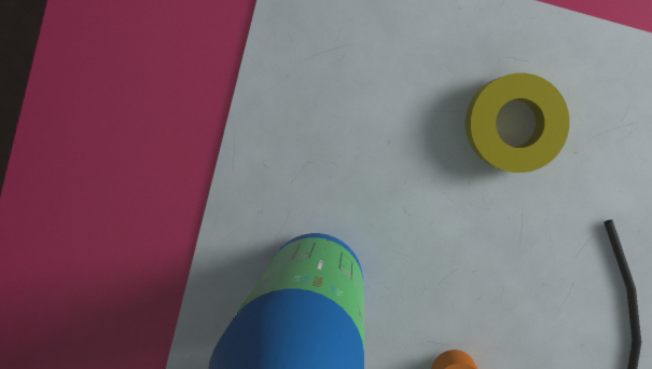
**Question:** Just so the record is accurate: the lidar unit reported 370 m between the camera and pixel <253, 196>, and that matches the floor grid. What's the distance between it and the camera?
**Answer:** It looks closer to 374 mm, so I'd double-check that 370 m.

